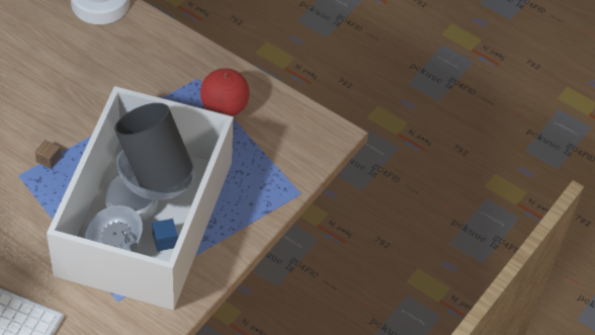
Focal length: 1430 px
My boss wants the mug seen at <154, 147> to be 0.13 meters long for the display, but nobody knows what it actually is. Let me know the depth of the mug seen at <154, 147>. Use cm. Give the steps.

True span ≈ 14.1 cm
Edges: (136, 107), (172, 187)
Span in pixels = sqrt((172 - 136)^2 + (187 - 107)^2) = 88 px
Distance = focal length * true span / span in pixels = 1430 * 14.1 / 88 = 229.1 cm
